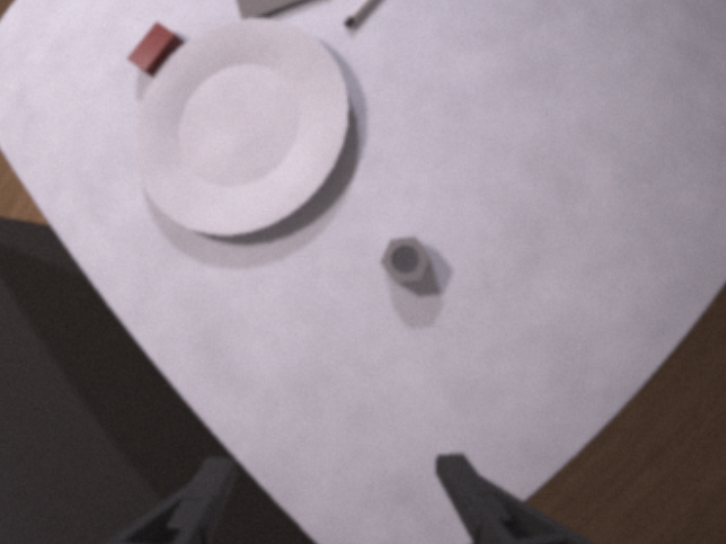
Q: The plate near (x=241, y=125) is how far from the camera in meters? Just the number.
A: 0.475
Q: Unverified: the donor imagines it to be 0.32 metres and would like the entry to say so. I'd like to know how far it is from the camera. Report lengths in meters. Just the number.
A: 0.475
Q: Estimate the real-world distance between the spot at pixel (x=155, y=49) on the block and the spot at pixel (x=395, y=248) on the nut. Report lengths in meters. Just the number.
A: 0.343
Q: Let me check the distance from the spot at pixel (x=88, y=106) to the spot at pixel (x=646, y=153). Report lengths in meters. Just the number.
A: 0.624
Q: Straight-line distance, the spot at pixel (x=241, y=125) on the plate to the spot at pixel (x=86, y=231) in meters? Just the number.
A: 0.222
